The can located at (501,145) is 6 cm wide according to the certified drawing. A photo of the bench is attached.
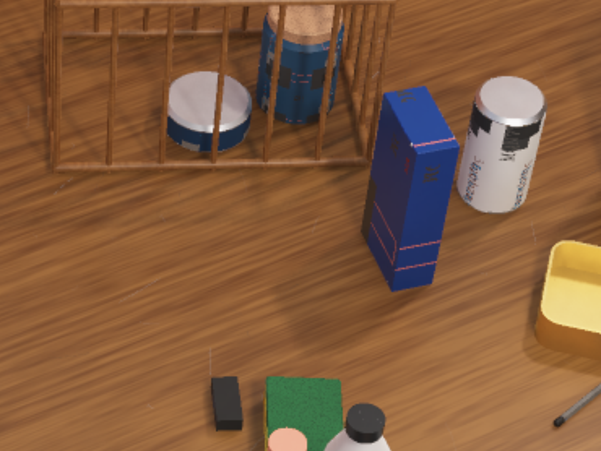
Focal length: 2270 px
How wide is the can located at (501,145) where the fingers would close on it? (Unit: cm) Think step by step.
Actual size = 6.0 cm, as given
There's nothing to calculate: the width is 6.0 cm.
